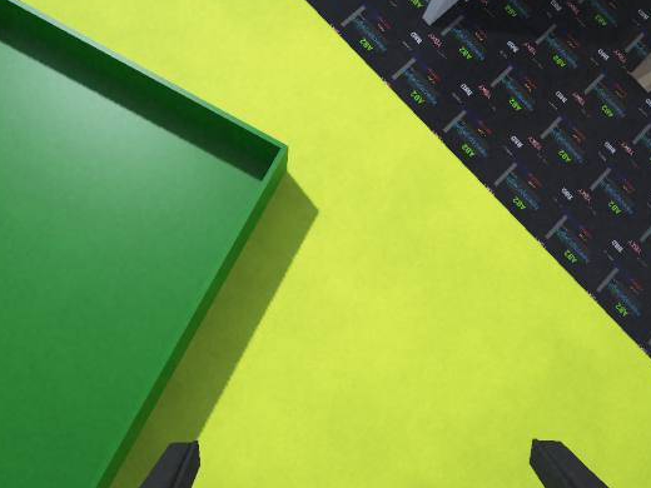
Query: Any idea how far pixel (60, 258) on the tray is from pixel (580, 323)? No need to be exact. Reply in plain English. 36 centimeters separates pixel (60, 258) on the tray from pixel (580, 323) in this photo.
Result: Measured point to point, pixel (60, 258) on the tray and pixel (580, 323) are 36 centimeters apart.
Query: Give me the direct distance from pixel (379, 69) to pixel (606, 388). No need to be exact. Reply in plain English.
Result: Straight-line distance, pixel (379, 69) to pixel (606, 388): 163 centimeters.
